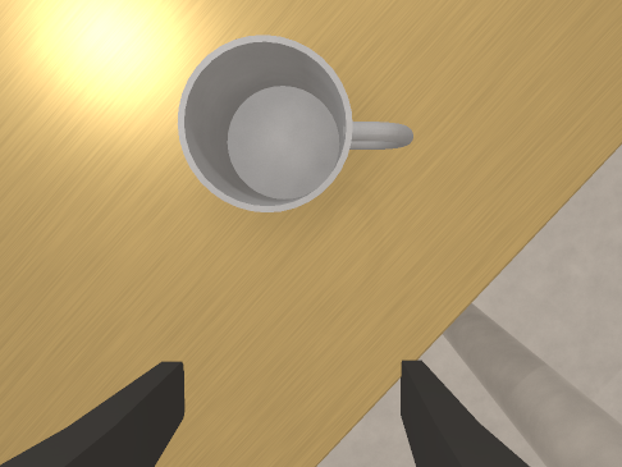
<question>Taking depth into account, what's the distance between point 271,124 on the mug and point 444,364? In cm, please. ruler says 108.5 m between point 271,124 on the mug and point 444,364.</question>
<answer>It looks closer to 108.5 cm, so I'd double-check that 108.5 m.</answer>
